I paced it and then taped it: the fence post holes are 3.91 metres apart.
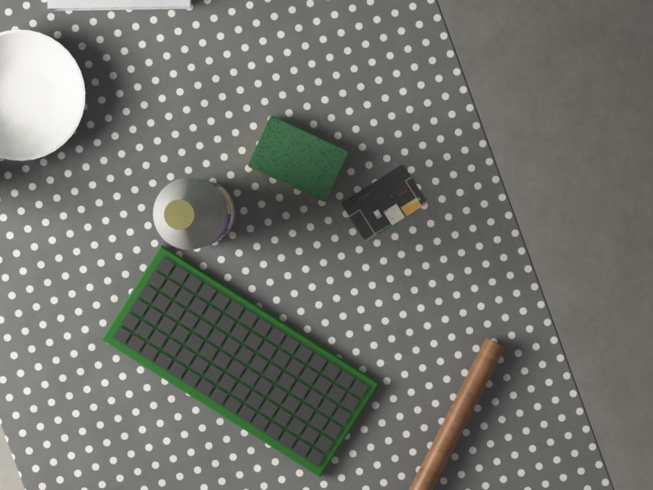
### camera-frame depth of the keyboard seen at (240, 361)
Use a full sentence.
The range from the camera to the keyboard seen at (240, 361) is 1.88 metres.

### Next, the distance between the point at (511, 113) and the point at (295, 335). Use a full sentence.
As the crow flies, the point at (511, 113) to the point at (295, 335) is 0.81 metres.

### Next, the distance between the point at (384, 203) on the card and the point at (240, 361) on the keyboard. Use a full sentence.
Going straight from the point at (384, 203) on the card to the point at (240, 361) on the keyboard covers 0.25 metres.

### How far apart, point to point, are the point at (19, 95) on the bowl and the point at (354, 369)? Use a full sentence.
The 3D distance between the point at (19, 95) on the bowl and the point at (354, 369) comes to 0.5 metres.

